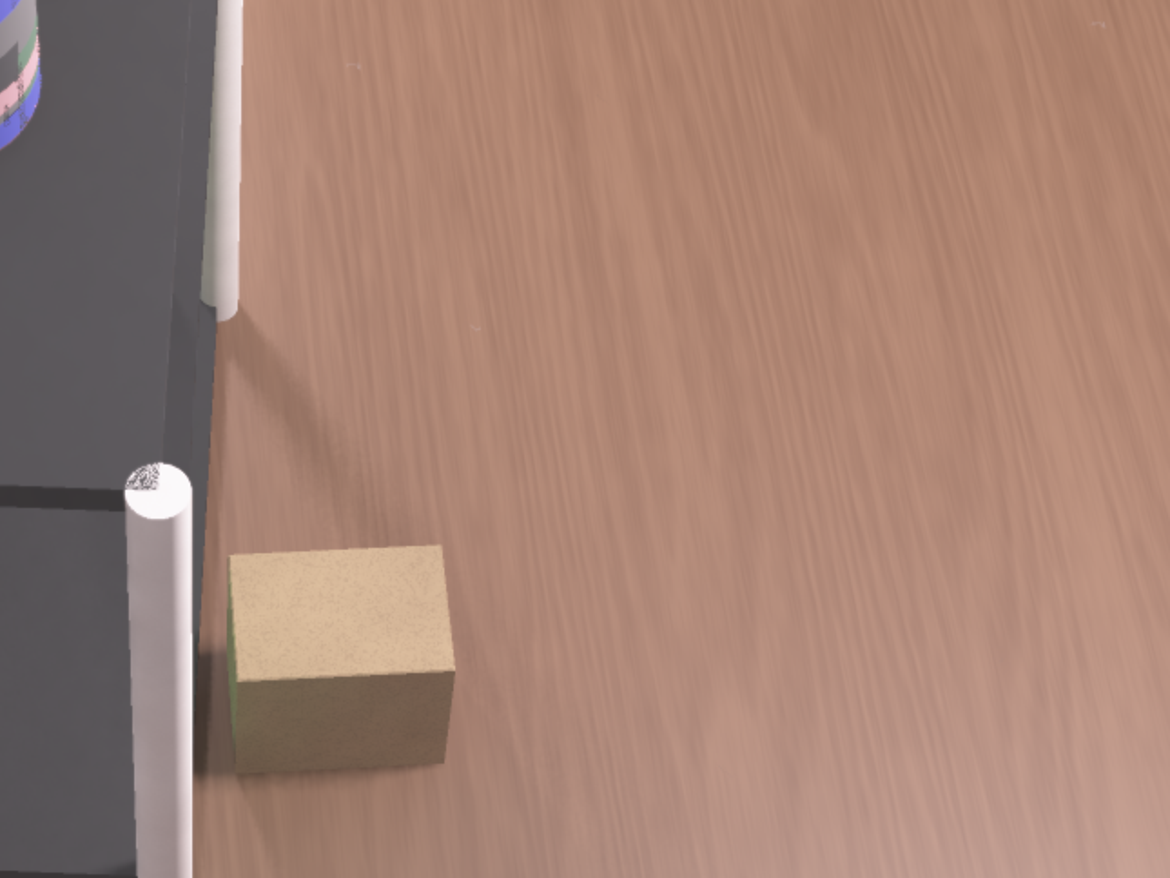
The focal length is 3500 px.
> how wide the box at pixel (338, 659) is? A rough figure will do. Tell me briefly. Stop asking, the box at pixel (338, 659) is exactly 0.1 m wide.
0.1 m
